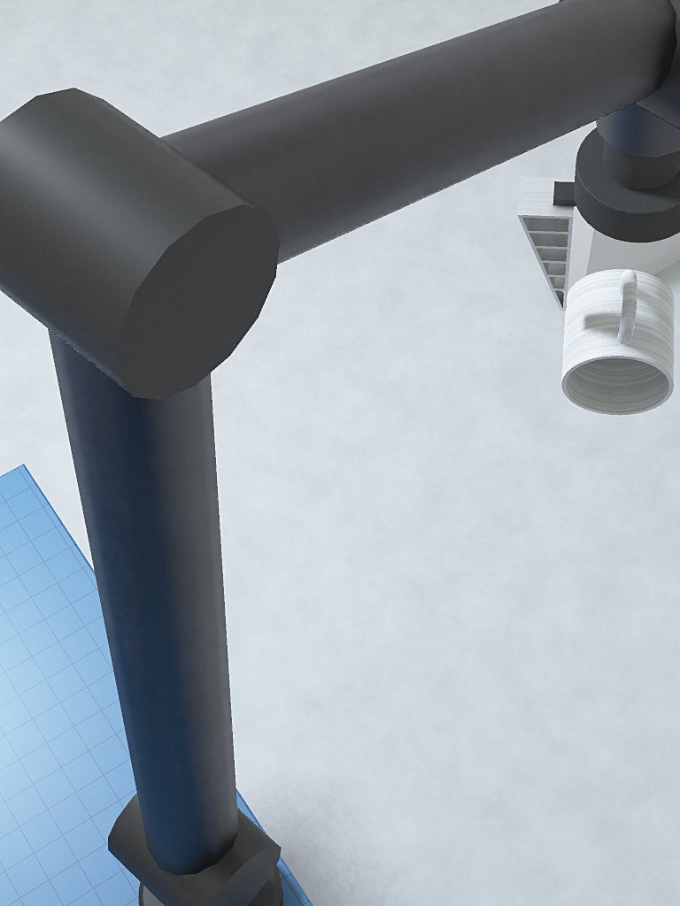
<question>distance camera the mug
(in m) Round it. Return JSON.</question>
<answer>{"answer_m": 1.03}</answer>
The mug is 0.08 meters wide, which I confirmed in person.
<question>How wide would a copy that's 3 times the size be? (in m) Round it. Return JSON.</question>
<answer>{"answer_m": 0.24}</answer>
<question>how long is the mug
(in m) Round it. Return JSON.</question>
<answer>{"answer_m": 0.11}</answer>
